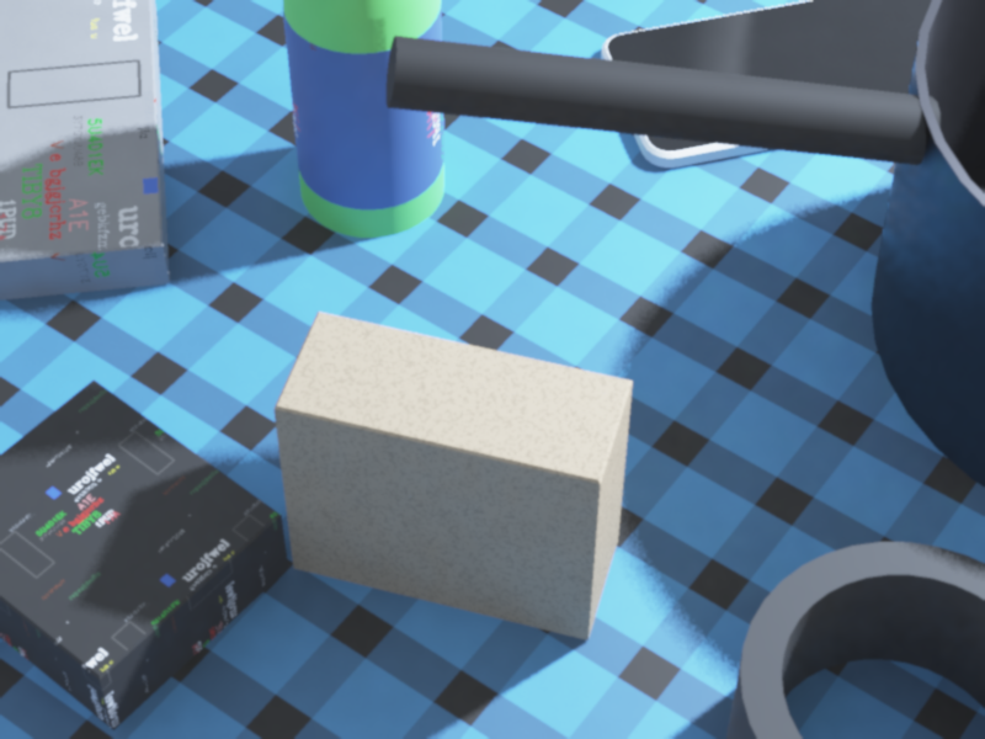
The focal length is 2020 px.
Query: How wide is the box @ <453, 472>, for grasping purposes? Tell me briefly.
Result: Just about 0.11 m.
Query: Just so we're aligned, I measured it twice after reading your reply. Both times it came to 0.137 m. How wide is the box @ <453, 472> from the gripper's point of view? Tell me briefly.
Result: The stated value is 0.137 m.
